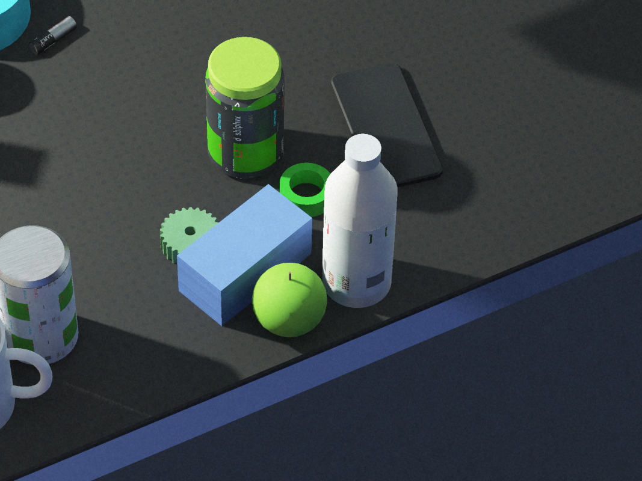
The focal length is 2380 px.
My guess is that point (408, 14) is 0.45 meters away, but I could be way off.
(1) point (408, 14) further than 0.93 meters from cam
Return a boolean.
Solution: true
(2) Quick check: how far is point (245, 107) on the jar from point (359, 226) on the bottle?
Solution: approx. 0.17 meters
